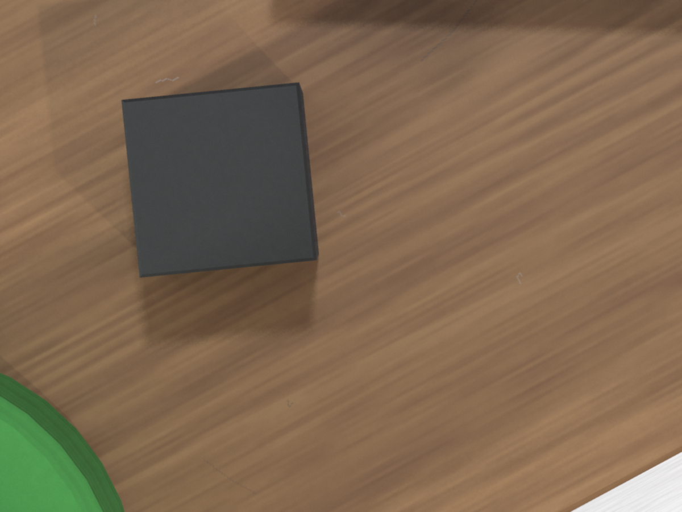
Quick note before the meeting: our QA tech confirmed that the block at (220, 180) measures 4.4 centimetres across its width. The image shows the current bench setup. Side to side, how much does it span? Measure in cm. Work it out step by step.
Physical size = 4.4 cm (as stated)
There's nothing to calculate: the width is 4.4 cm.
